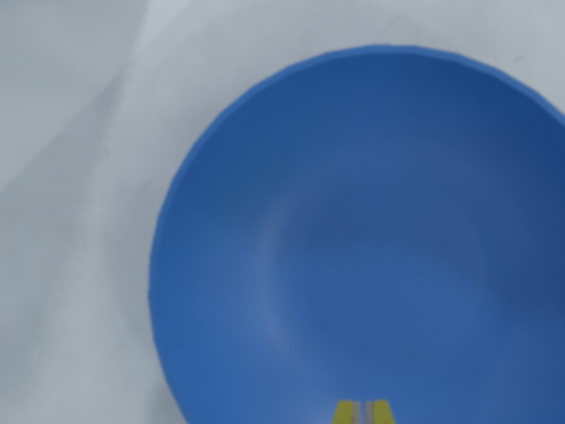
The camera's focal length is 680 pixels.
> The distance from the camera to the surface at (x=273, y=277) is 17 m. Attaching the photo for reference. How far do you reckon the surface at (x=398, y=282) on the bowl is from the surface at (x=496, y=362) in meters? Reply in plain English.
0.051 m
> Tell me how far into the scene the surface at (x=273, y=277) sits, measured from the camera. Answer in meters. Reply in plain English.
It looks closer to 0.299 m, so I'd double-check that 17 m.
